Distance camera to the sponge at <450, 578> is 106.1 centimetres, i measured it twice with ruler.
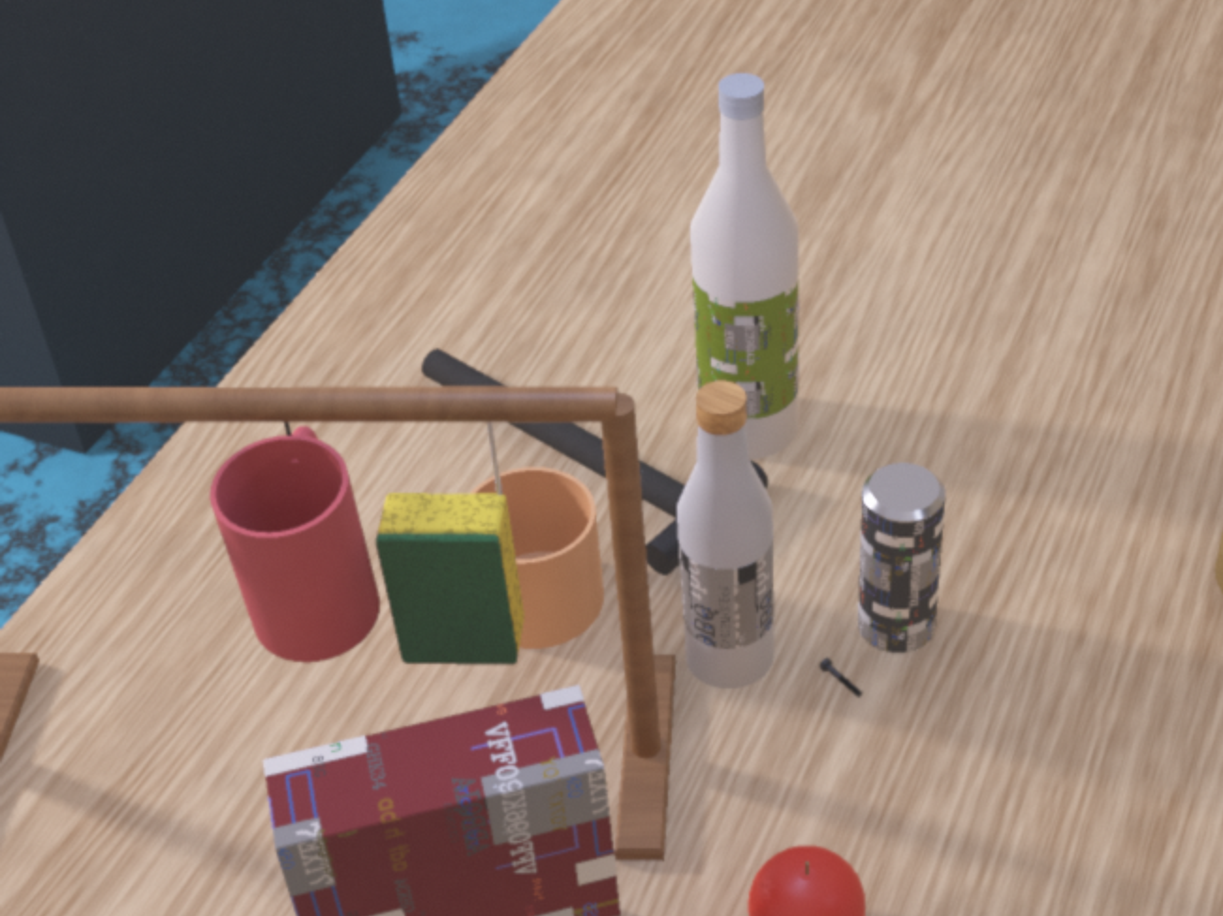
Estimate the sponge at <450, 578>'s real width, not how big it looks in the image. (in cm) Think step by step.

Distance = 106.1 cm (from the question)
Edges: (384, 579), (518, 579)
Span in the image = 518 - 384 = 134 px
Focal length ≈ 1890 px
True span = distance · span in the image / focal length = 106.1 · 134 / 1890 = 7.5 cm
